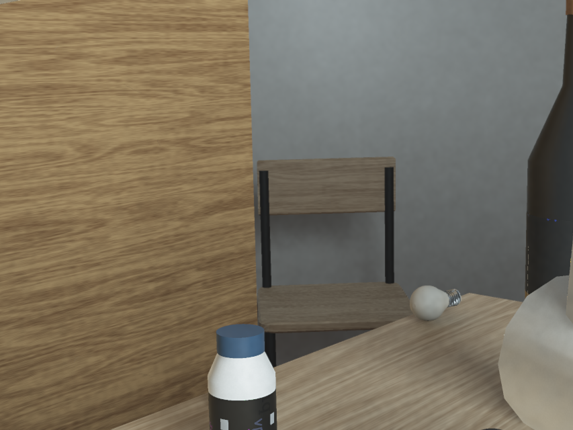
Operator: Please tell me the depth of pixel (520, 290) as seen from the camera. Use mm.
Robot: approx. 3520 mm
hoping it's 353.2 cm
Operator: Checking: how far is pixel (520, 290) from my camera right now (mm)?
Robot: approx. 3520 mm
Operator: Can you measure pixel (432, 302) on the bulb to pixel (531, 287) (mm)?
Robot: approx. 263 mm
